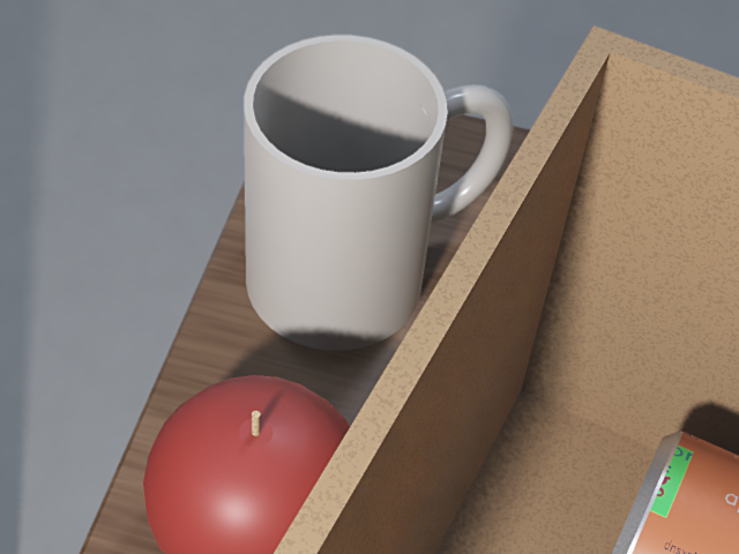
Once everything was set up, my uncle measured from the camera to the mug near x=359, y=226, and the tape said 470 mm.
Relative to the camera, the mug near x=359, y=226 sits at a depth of 470 mm.
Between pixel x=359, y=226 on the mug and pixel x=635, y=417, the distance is 120 mm.
